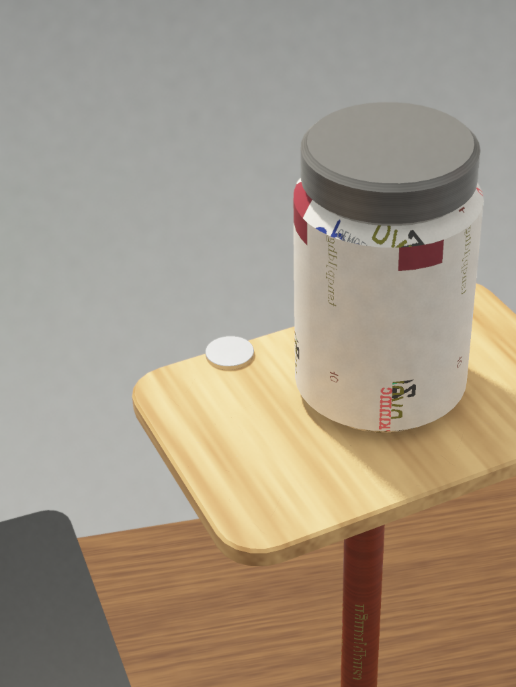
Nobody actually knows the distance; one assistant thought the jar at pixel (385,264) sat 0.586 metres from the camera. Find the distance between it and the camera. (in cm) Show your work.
True size ≈ 11.0 cm
Edge pixels: (388, 102), (388, 432)
Size in the image = 432 - 102 = 330 px
Focal length ≈ 1320 px
Depth = focal length * true size / size in the image = 1320 * 11.0 / 330 = 44.0 cm
